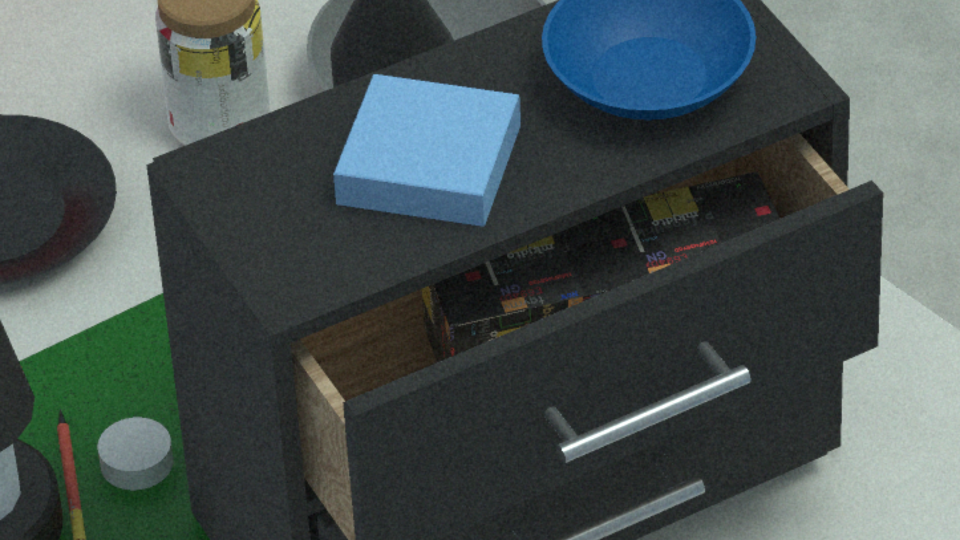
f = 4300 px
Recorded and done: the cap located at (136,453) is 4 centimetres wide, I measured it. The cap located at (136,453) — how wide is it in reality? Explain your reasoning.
Real size ≈ 4.0 cm (given)
So the width is 4.0 cm.
